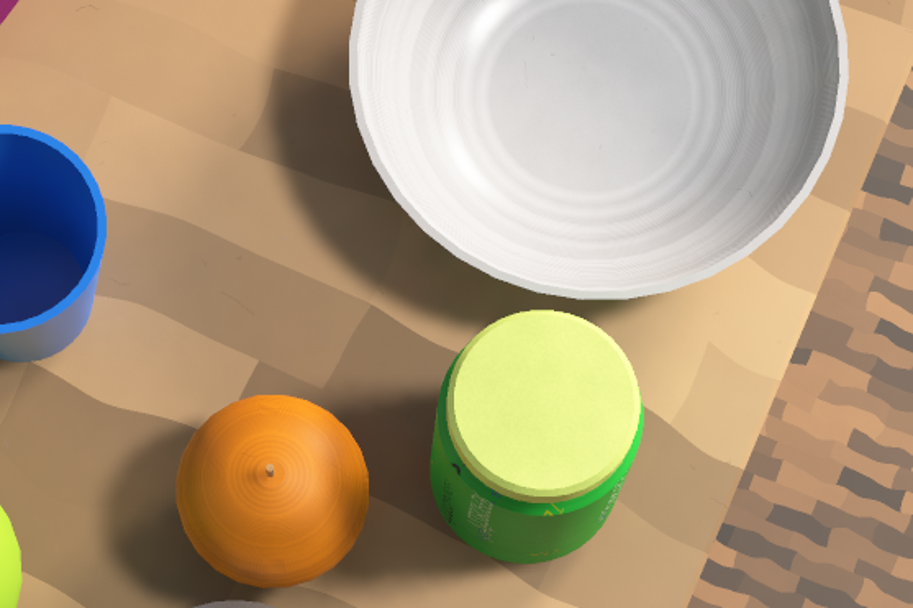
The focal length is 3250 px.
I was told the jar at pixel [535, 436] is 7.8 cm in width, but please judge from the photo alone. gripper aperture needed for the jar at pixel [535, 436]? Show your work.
Depth ≈ 102.4 cm
Edge pixels: (436, 417), (632, 456)
Size in the image = √((632 − 436)² + (456 − 417)²) = 200 px
Physical size = depth × size in the image / focal length = 102.4 × 200 / 3250 = 6.3 cm
